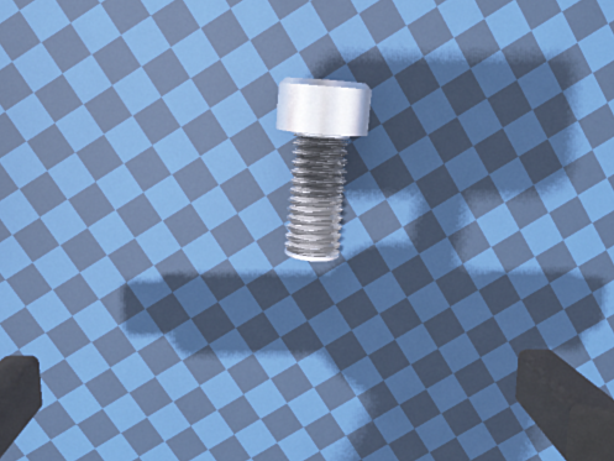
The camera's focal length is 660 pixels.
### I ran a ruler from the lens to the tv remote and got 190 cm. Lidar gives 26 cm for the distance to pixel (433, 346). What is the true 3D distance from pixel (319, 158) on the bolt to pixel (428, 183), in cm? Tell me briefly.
I get 4.8 cm.

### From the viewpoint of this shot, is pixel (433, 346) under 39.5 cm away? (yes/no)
Yes

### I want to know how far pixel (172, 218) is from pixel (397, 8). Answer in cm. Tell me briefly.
Straight line: 11 cm.

